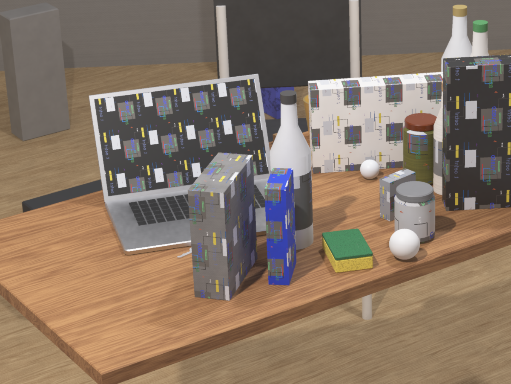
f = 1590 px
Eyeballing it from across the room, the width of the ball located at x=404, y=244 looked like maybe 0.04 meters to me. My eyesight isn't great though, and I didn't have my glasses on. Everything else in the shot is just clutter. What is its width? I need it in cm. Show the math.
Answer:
Depth ≈ 291.8 cm
Edges: (393, 233), (415, 254)
Span in the image = √((415 - 393)² + (254 - 233)²) = 30 px
Actual span = depth · span in the image / focal length = 291.8 · 30 / 1590 = 5.5 cm
